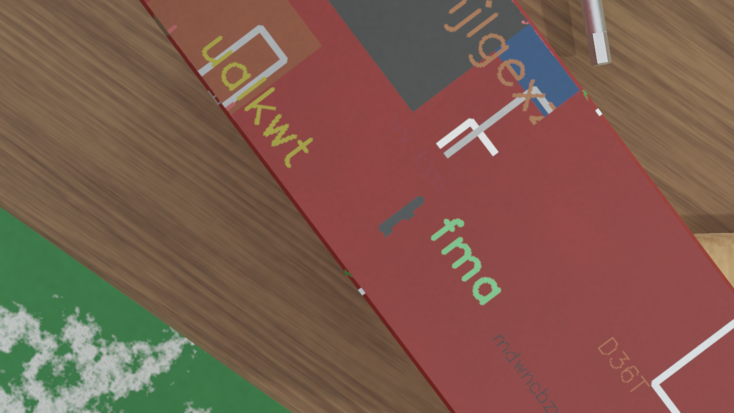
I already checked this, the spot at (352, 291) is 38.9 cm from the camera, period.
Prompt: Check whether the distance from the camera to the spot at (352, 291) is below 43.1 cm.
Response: Yes

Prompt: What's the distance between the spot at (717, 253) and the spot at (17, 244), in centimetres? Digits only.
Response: 56.3

